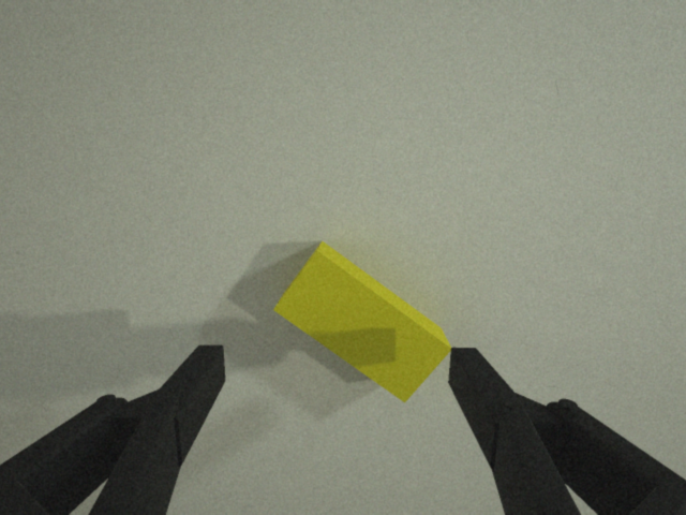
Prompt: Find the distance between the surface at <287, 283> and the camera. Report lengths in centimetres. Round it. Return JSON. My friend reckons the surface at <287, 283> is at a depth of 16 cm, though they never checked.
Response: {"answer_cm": 20}

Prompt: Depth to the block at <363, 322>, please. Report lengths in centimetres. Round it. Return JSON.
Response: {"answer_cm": 17}

